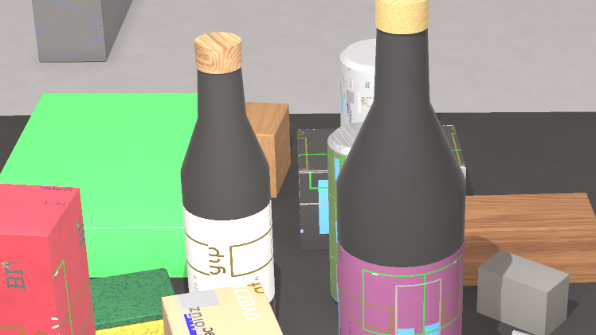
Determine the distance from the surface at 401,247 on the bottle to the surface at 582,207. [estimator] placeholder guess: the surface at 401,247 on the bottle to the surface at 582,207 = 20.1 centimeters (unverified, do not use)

31.6 centimeters

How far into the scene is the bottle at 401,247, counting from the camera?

78.3 centimeters

